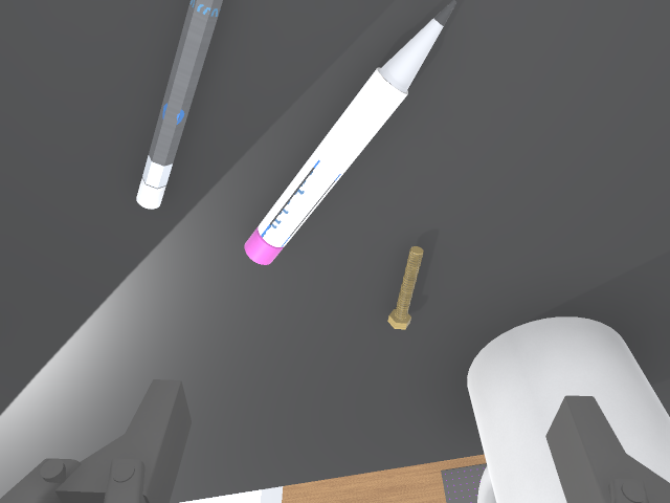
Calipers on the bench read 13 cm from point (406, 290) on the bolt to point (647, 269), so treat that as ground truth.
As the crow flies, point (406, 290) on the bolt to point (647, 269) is 13 cm.
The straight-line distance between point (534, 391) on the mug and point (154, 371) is 22 cm.
